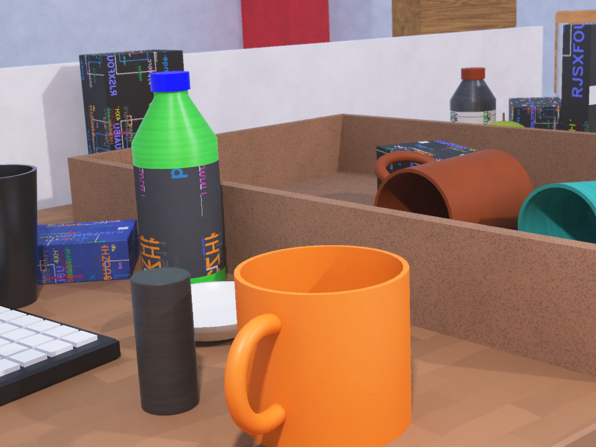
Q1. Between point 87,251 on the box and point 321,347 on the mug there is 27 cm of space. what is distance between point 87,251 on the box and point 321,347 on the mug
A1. 27 cm

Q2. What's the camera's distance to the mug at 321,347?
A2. ~31.9 cm

